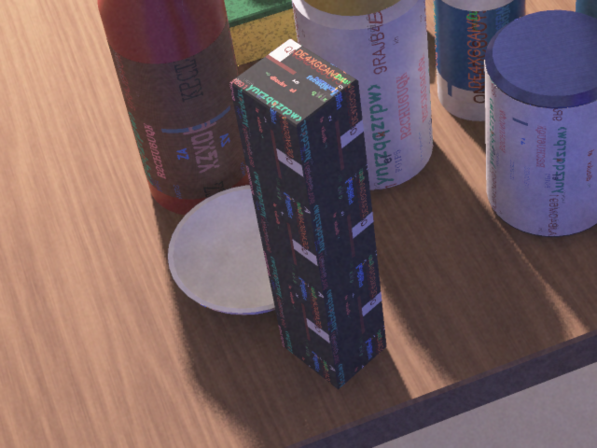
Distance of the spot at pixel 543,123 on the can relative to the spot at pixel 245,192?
It comes to 18.4 centimetres.

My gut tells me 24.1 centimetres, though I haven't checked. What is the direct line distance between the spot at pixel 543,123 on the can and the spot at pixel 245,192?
Close to 18.4 centimetres.

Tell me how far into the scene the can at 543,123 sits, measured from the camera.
That's 71.2 centimetres.

